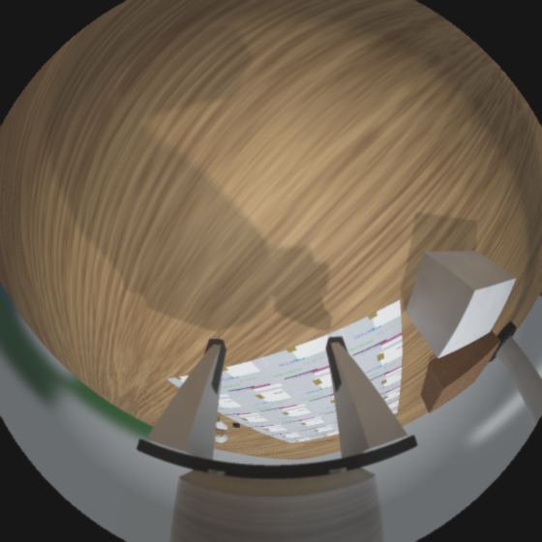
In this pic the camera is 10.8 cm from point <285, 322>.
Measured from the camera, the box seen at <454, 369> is 11.4 cm away.
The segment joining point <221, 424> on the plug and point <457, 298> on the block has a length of 27.6 cm.
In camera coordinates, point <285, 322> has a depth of 10.8 cm.
